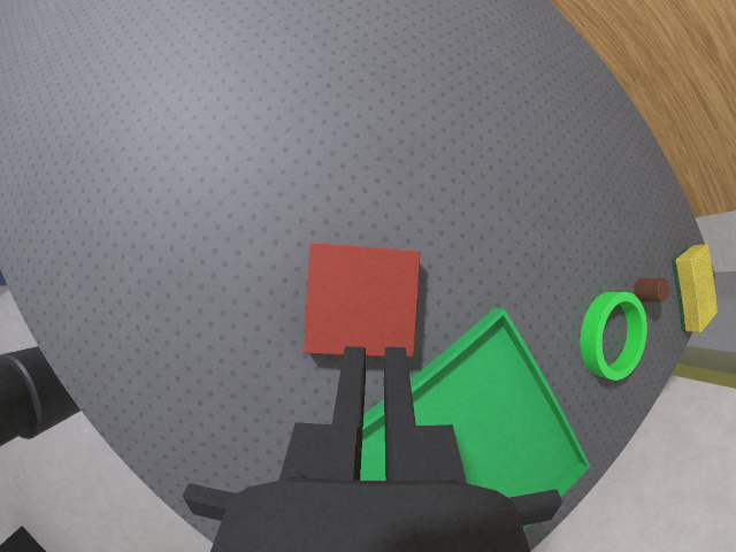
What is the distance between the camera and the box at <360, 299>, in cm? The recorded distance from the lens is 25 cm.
25 centimetres
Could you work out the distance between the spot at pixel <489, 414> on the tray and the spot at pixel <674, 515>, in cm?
58.9 centimetres
